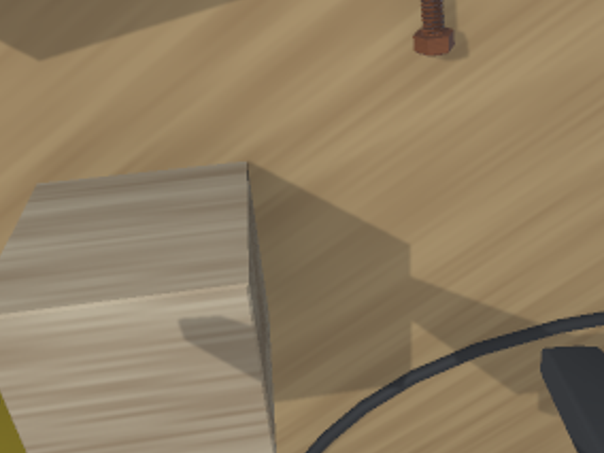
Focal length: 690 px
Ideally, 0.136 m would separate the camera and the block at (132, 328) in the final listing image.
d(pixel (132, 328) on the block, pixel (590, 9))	0.117 m
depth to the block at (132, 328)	0.126 m
